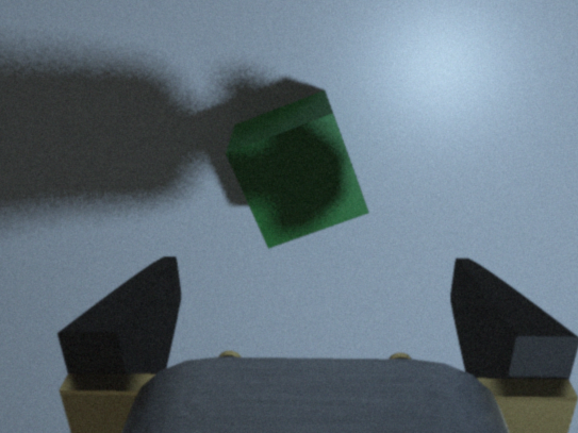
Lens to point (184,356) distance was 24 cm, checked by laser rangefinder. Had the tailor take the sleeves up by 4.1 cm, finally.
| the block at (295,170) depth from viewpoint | 17.1 cm |
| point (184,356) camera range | 24 cm |
